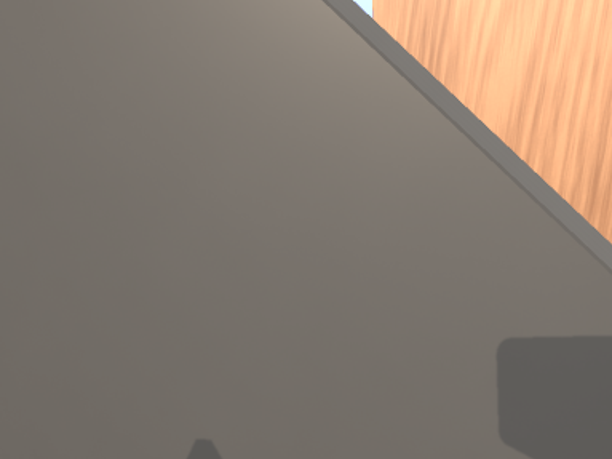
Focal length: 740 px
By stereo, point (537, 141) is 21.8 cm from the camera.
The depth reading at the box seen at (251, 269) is 20.6 cm.
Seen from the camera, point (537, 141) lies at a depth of 21.8 cm.
